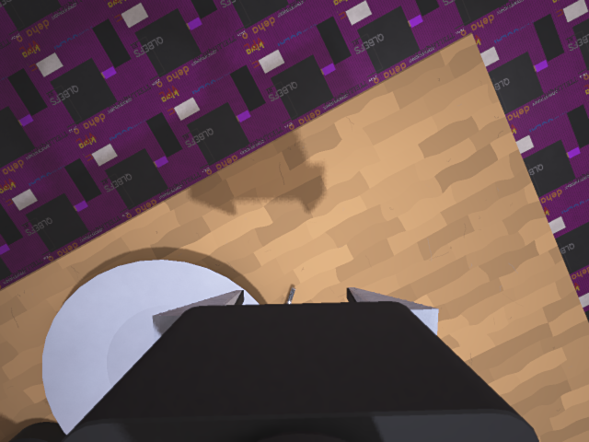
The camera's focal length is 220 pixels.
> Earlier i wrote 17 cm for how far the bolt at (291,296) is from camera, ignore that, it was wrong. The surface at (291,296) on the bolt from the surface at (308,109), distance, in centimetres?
79.6 cm
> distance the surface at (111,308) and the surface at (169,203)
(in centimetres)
12.6 cm
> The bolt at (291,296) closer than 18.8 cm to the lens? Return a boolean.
false
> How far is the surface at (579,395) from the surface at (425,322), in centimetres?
36.6 cm
